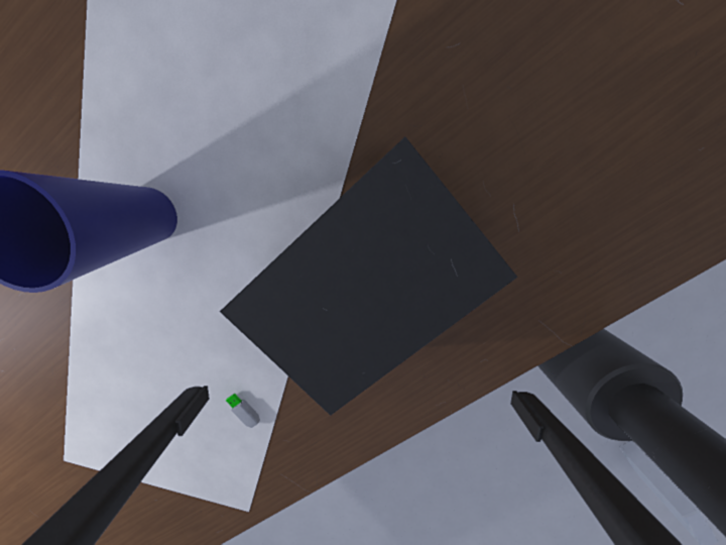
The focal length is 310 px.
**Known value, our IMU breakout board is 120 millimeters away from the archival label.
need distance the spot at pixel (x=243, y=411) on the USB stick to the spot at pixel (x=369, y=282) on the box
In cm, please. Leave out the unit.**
23.4

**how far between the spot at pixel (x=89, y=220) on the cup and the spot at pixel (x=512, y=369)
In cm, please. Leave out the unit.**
37

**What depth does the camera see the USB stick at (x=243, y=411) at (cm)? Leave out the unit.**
33.3

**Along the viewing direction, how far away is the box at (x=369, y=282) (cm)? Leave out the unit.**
20.4

